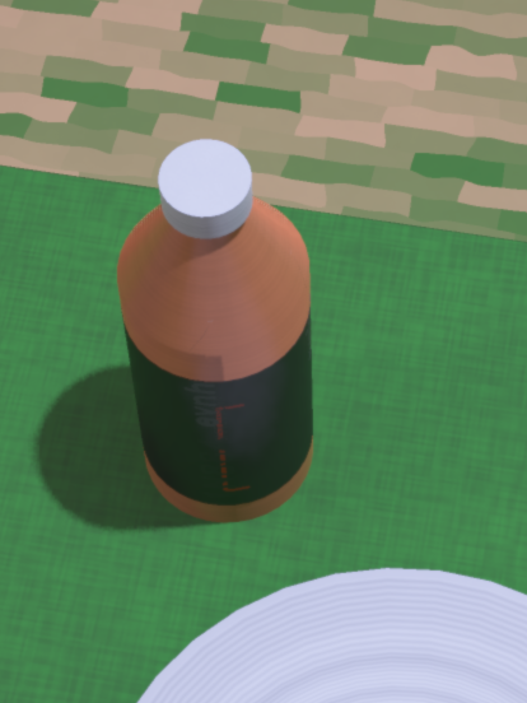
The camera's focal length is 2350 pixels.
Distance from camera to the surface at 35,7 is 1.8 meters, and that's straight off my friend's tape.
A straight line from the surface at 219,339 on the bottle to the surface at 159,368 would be 0.027 meters long.
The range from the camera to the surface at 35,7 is 1.8 meters.
